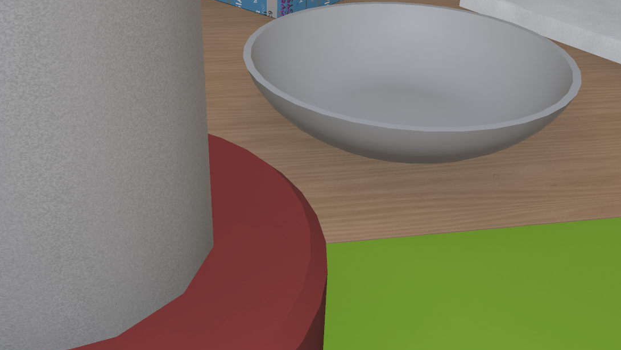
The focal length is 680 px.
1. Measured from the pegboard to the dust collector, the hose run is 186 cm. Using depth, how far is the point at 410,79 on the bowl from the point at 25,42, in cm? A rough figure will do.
24
